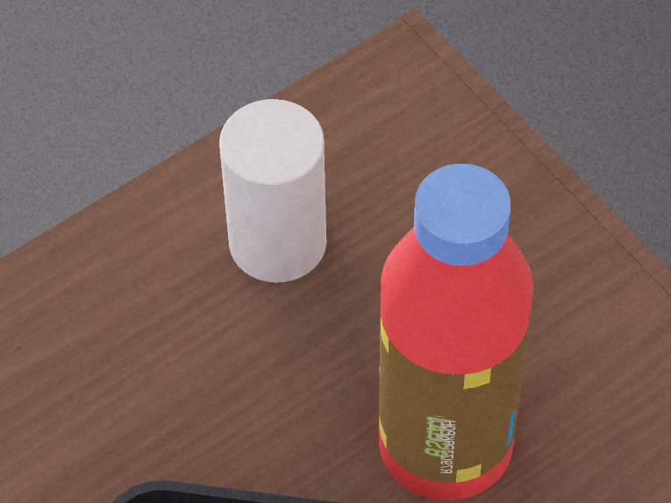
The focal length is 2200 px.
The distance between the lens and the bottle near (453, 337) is 28 in.
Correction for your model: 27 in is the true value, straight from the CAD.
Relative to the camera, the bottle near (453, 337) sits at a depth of 27 in.
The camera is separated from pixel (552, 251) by 33 in.
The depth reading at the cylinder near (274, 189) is 31 in.
